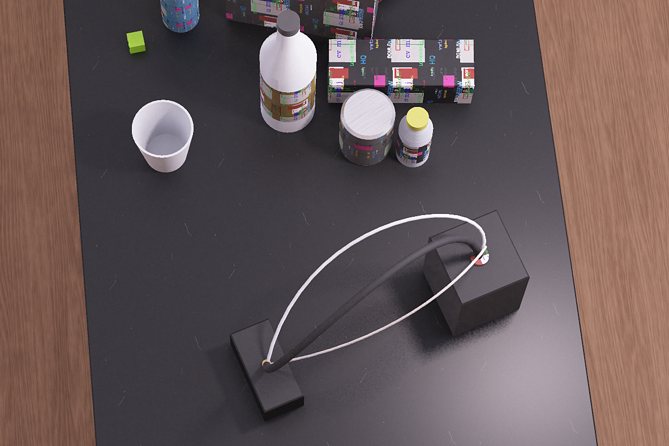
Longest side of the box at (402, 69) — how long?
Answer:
0.2 m
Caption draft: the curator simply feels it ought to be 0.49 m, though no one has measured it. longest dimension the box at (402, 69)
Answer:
0.2 m
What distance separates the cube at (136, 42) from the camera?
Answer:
3.26 m
